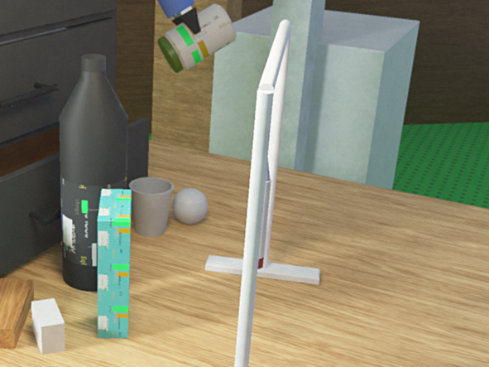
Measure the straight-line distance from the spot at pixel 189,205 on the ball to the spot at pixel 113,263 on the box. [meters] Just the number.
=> 0.336
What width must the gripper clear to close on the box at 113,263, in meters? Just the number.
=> 0.037
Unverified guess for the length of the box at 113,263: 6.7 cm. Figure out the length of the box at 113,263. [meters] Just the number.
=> 0.18
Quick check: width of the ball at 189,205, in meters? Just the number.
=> 0.055
